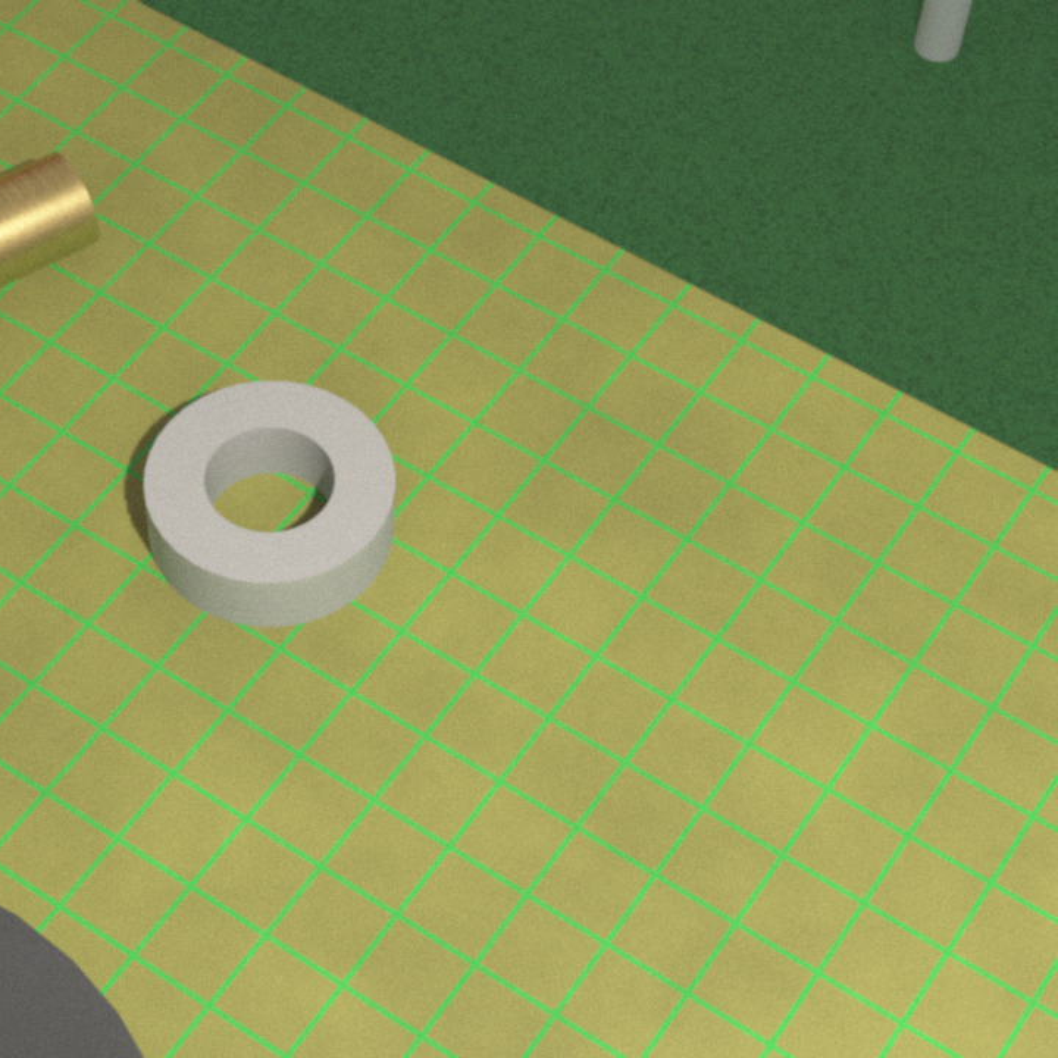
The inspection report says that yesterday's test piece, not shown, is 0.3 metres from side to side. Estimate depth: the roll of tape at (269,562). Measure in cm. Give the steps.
Actual size: about 6.0 cm
Opposite edges: (146, 504), (394, 504)
Size in pixels = 394 - 146 = 248 px
Focal length: about 2580 px
Distance = focal length * actual size / size in pixels = 2580 * 6.0 / 248 = 62.4 cm
